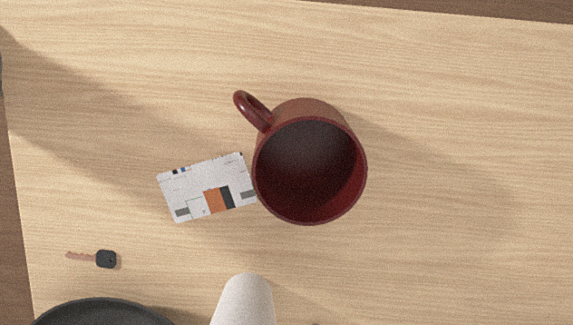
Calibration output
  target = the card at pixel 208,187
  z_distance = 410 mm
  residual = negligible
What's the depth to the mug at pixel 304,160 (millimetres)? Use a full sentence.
The camera sees the mug at pixel 304,160 at a depth of 399 mm.

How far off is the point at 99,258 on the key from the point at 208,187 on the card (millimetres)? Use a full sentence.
Measured point to point, the point at 208,187 on the card and the point at 99,258 on the key are 138 mm apart.

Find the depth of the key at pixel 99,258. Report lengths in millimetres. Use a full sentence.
The z-distance from the camera to the key at pixel 99,258 is 430 mm.

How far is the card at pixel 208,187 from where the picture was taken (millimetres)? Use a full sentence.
The camera sees the card at pixel 208,187 at a depth of 410 mm.

